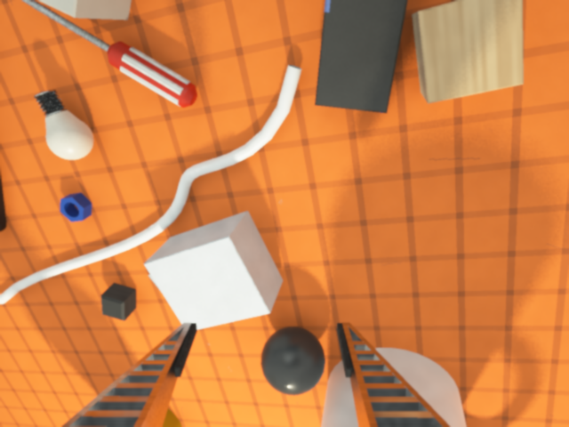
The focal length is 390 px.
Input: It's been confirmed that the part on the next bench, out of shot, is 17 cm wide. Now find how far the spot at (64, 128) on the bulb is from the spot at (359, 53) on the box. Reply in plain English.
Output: About 15.6 cm.
